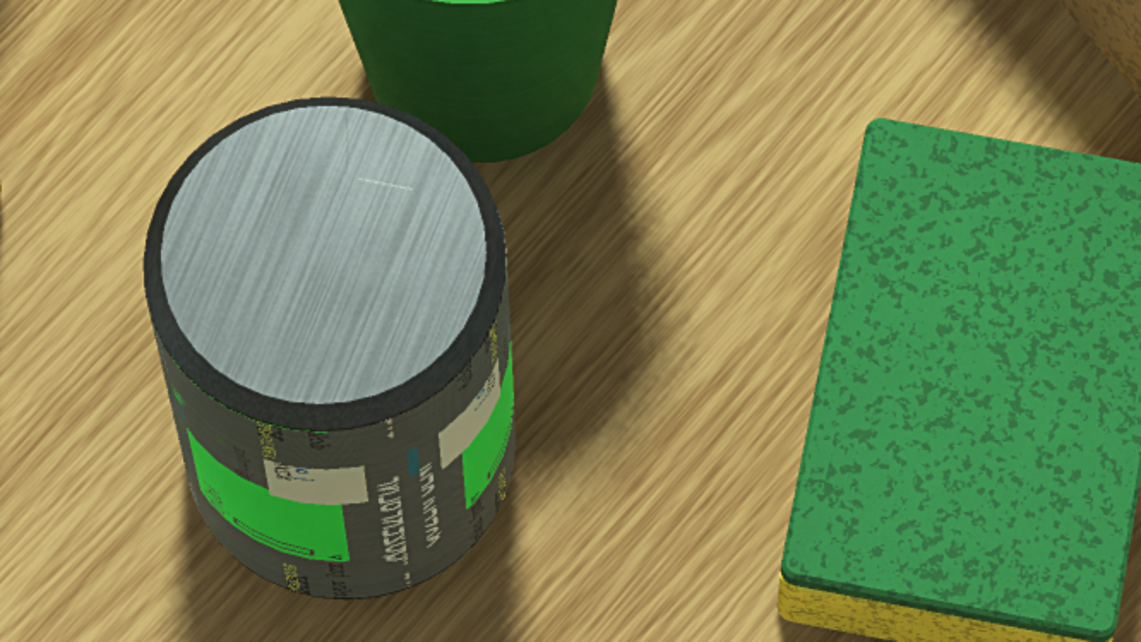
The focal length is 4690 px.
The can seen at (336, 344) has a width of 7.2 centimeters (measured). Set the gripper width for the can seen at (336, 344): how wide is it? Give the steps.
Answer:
Real size ~ 7.2 cm (your figure)
There's nothing to calculate: the width is 7.2 cm.
